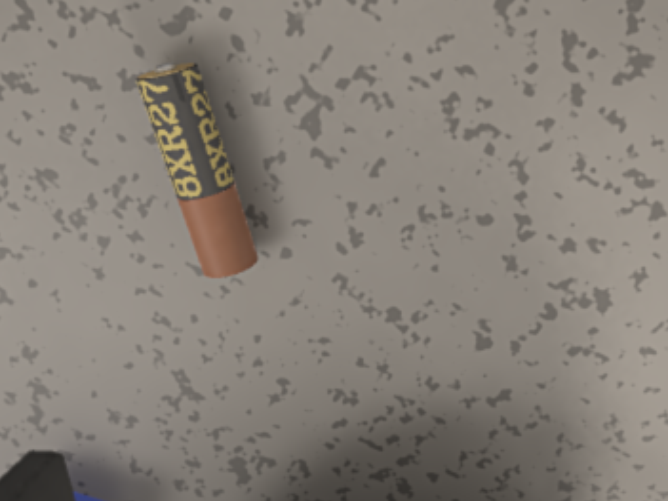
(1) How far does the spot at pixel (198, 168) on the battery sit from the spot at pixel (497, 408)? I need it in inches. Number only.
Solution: 4.1
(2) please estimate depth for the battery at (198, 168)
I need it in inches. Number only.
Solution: 7.9
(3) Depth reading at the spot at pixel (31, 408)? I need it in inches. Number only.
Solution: 10.2
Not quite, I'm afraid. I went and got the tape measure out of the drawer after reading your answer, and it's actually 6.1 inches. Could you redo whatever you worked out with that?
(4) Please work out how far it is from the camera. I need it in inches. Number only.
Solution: 6.1
